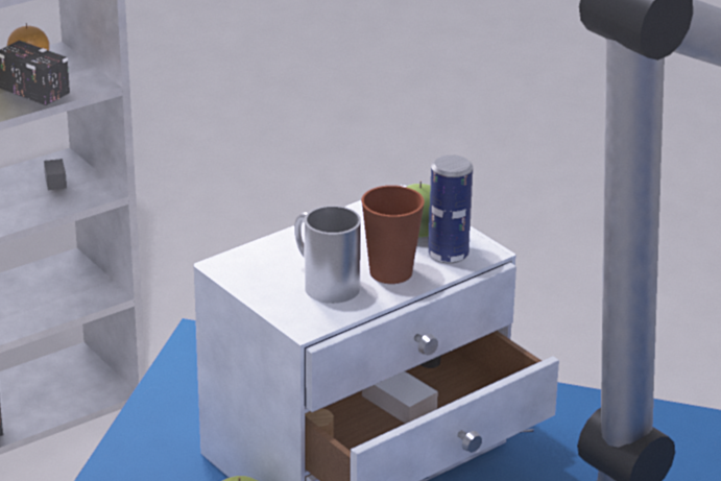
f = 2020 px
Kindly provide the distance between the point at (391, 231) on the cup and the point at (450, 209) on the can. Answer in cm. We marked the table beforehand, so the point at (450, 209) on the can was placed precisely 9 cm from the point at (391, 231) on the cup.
9 cm
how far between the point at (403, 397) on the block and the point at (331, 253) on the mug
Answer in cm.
25 cm
